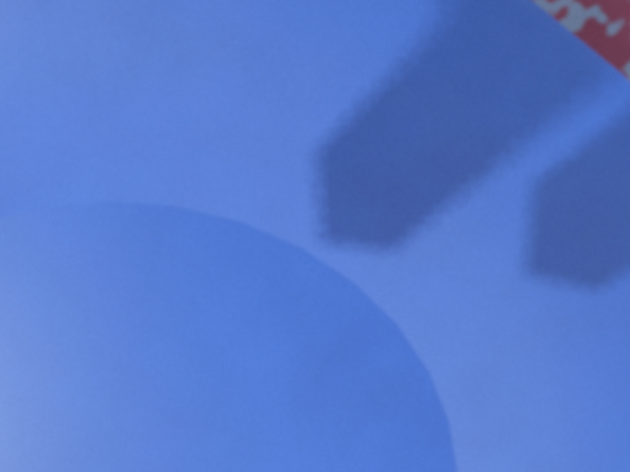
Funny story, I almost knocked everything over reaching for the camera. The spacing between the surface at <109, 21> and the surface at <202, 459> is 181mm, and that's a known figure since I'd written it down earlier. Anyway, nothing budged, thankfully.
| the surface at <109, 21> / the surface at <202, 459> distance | 181mm |
